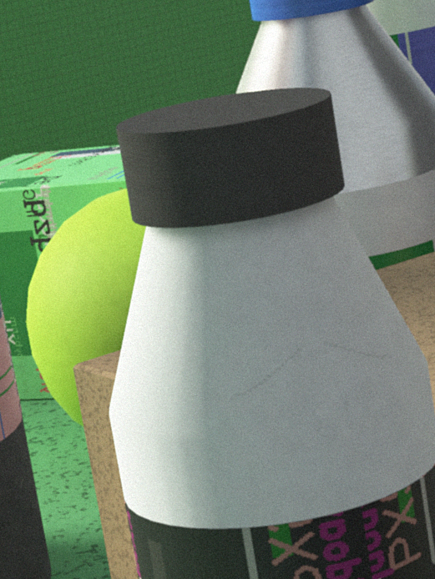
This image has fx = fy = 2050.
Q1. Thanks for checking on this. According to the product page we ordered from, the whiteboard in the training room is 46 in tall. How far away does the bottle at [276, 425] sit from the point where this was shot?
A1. 10.6 in.

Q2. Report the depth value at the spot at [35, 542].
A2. 19 in.

